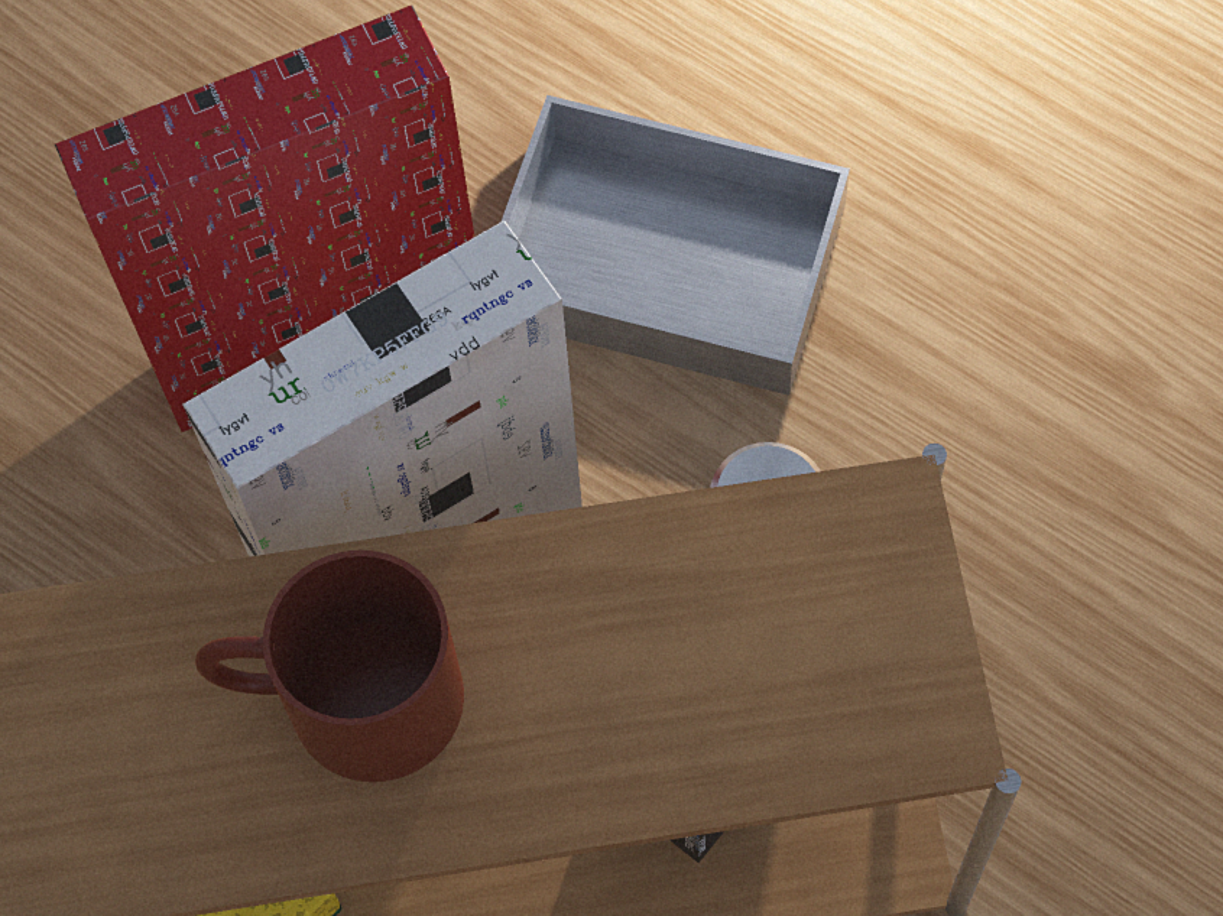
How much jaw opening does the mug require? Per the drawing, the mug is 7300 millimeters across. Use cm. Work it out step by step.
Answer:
7300 millimeters can't be right, so I'll go by the picture.
Depth ≈ 113.0 cm
Edges: (277, 598), (454, 730)
Size in the image = √((454 − 277)² + (730 − 598)²) = 221 px
Focal length ≈ 2460 px
True size = depth × size in the image ÷ focal length = 113.0 × 221 ÷ 2460 = 10.2 cm
